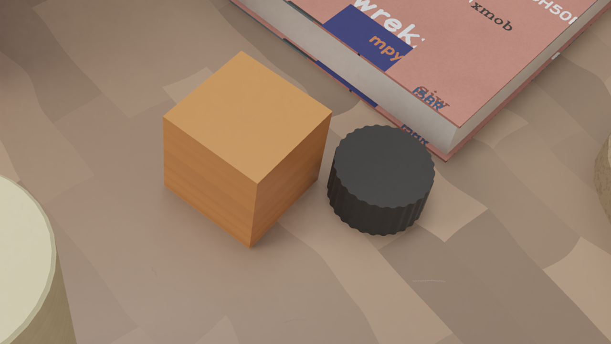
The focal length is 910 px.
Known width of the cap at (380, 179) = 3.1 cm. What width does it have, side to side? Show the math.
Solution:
Actual span ≈ 3.1 cm, as given
There's nothing to calculate: the width is 3.1 cm.
